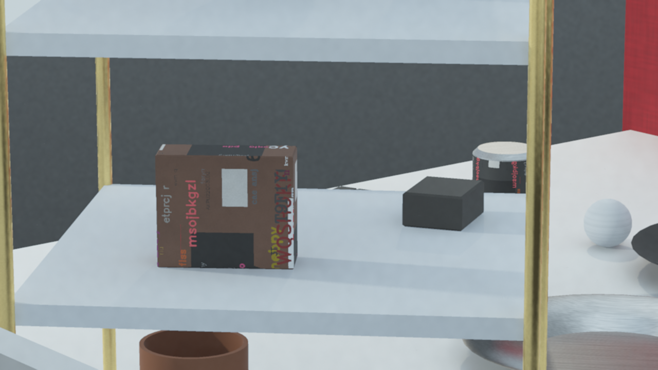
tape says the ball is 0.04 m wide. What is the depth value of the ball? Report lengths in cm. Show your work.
Physical size = 4.0 cm (given)
Opposite edges: (590, 205), (624, 239)
Size in the image = sqrt((624 - 590)**2 + (239 - 205)**2) = 48 px
Focal length ~ 2450 px
Distance from the camera = focal length * physical size / size in the image = 2450 * 4.0 / 48 = 204.2 cm
